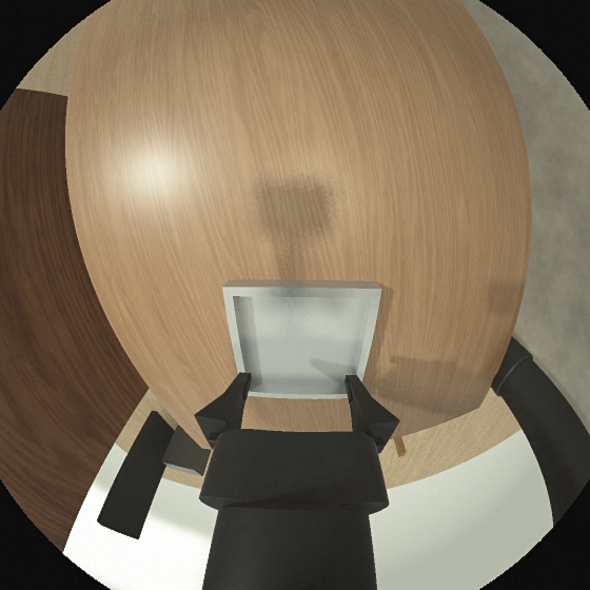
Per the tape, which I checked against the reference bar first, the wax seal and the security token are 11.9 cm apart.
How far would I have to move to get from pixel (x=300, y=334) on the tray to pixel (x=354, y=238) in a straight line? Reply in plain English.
Pixel (x=300, y=334) on the tray and pixel (x=354, y=238) are 9.2 cm apart.
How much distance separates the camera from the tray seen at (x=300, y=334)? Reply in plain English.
The scene depth at the tray seen at (x=300, y=334) is 18.7 cm.
